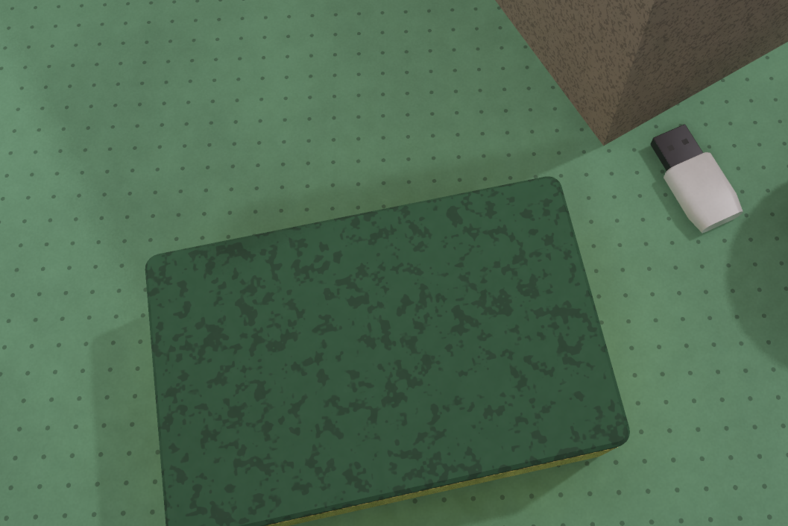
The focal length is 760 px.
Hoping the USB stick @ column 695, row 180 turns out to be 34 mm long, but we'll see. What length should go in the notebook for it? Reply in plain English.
The span of the USB stick @ column 695, row 180 along its longest direction is 35 mm.

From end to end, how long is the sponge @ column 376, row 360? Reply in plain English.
The overall length of the sponge @ column 376, row 360 works out to 113 mm.

